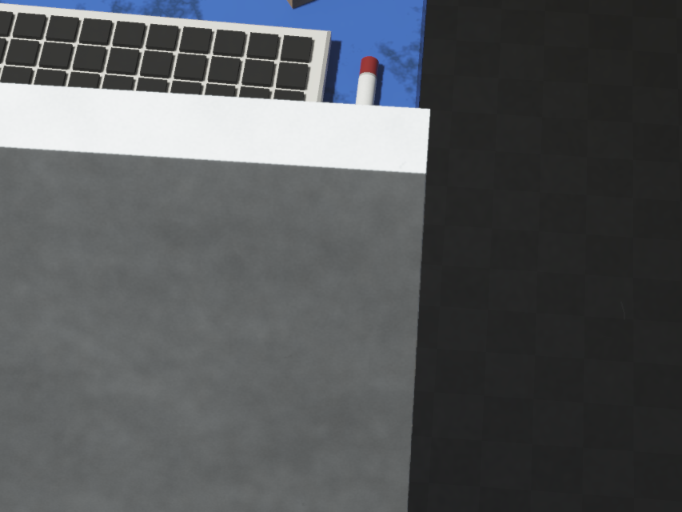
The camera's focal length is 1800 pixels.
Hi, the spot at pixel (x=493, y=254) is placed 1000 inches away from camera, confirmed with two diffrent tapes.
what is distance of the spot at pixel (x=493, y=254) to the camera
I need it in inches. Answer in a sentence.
That 1000 inches doesn't fit this picture. I'd estimate 65.6 inches.
